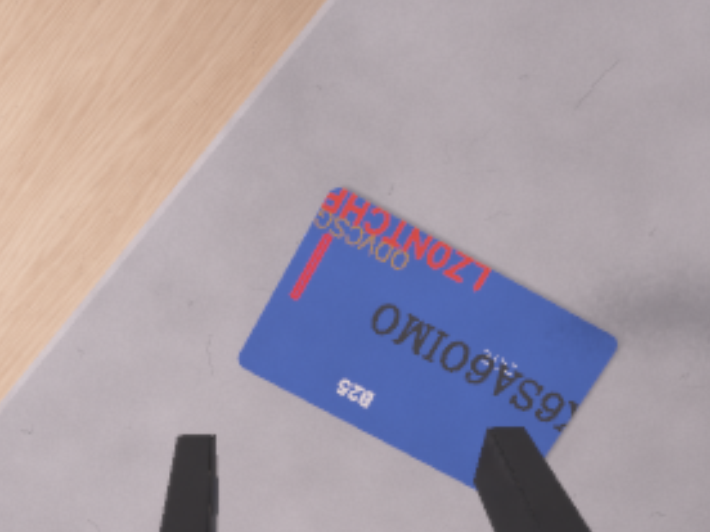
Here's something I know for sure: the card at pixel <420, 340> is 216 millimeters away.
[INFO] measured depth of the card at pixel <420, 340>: 216 millimeters.
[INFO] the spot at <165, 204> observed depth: 197 millimeters.
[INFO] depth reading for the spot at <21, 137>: 999 millimeters.
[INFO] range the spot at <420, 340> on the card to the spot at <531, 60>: 97 millimeters.
